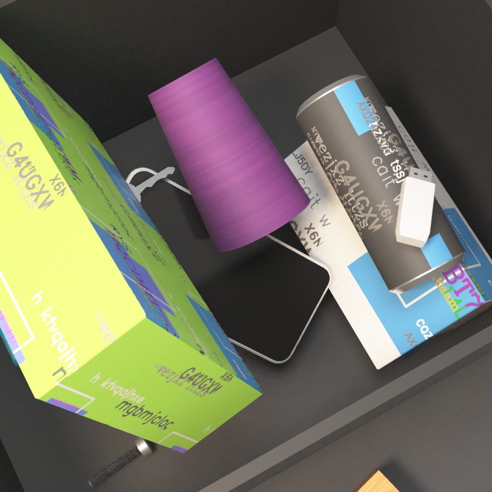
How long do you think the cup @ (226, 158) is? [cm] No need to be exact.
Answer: Along its longest axis, the cup @ (226, 158) measures 11 centimetres.
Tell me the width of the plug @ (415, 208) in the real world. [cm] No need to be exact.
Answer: Measured across, the plug @ (415, 208) comes to 2 centimetres.
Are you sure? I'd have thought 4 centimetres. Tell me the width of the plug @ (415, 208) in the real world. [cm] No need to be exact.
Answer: In reality, the plug @ (415, 208) is 2 centimetres wide.
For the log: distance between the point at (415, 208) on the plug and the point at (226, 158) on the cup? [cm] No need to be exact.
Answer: The segment joining the point at (415, 208) on the plug and the point at (226, 158) on the cup has a length of 11 centimetres.
